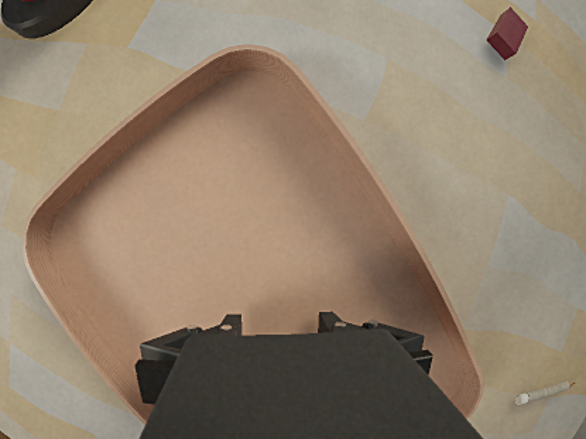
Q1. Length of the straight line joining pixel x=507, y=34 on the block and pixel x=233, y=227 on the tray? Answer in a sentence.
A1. The distance from pixel x=507, y=34 on the block to pixel x=233, y=227 on the tray is 0.228 metres.

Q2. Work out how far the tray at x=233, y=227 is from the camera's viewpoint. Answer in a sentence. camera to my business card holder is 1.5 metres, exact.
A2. Measured from the camera, the tray at x=233, y=227 is 0.152 metres away.

